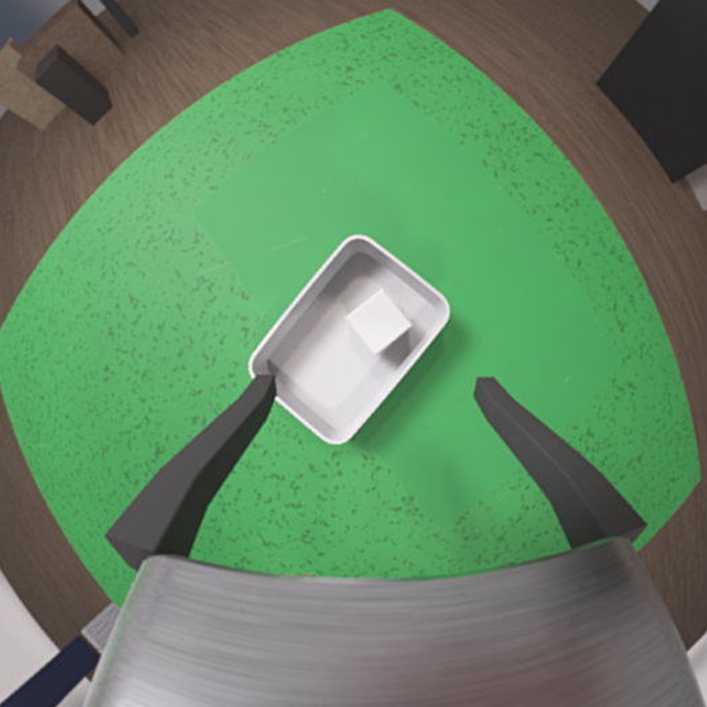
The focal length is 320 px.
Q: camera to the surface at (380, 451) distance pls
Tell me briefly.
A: Close to 0.246 m.
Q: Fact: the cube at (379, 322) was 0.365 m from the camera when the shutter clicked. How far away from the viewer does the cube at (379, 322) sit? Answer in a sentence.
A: It's 0.365 m.
